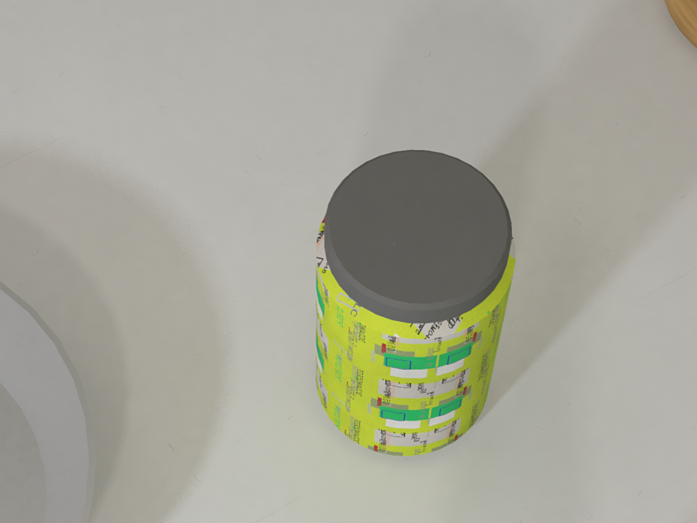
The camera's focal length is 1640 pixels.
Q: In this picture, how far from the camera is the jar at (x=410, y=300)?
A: 64.3 centimeters.
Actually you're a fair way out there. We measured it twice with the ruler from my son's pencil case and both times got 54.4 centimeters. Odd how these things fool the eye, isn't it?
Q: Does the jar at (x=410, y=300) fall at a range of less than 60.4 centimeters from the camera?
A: Yes.
